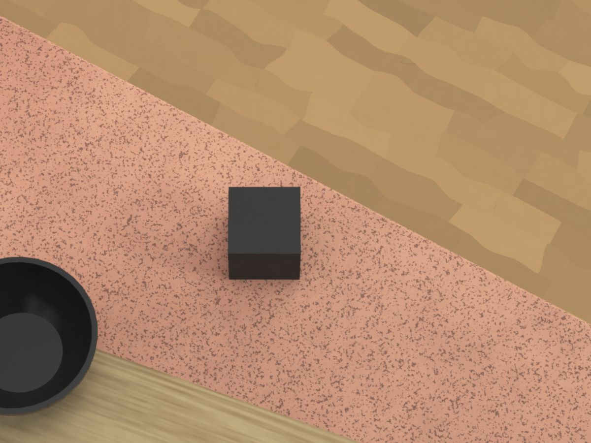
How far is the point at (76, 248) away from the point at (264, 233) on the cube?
4 inches
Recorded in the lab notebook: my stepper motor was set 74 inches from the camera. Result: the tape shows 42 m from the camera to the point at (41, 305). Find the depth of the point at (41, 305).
Roughly 42 inches. The 42 m figure must have the wrong number or unit.
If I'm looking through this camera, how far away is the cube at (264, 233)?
42 inches
